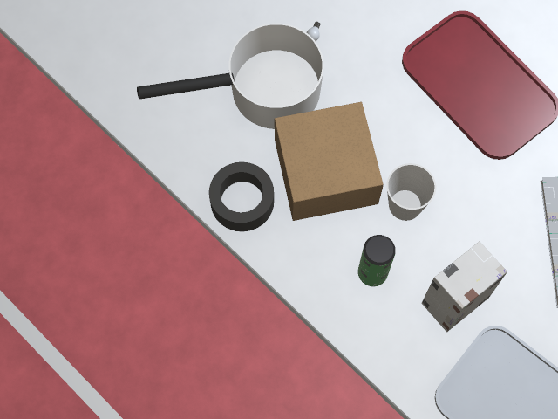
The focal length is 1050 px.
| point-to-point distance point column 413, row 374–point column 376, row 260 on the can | 0.22 m. |
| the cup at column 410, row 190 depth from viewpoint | 1.89 m. |
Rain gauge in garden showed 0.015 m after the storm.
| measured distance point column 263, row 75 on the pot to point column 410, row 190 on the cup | 0.35 m. |
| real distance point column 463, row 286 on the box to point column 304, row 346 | 0.83 m. |
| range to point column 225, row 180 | 1.85 m. |
